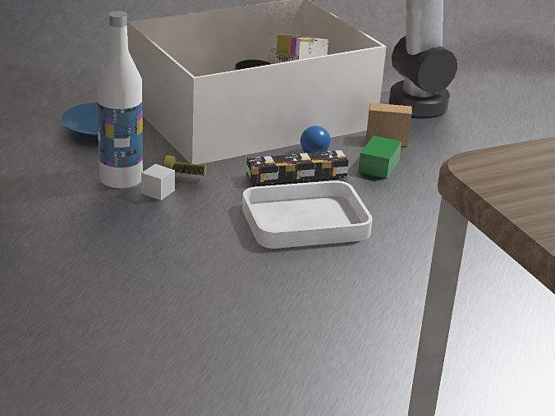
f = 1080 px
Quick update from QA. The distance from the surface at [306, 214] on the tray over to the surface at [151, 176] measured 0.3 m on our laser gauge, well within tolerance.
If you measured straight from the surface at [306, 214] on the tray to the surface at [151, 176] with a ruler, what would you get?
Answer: 0.3 m.
